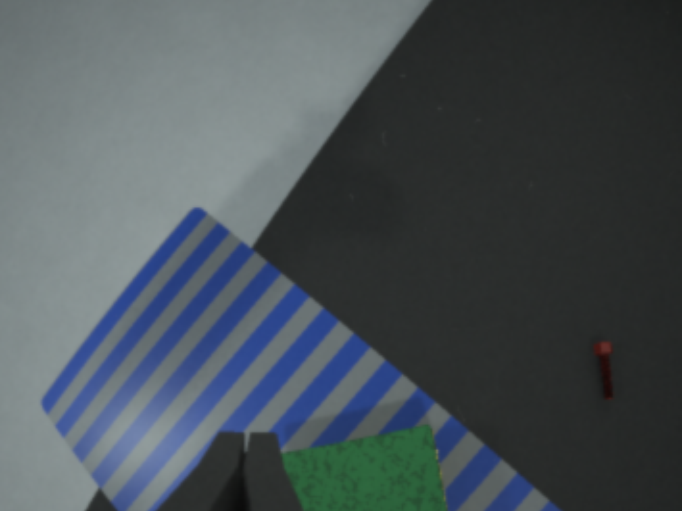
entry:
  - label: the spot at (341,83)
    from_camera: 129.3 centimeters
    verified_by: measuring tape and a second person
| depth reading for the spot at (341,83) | 129.3 centimeters |
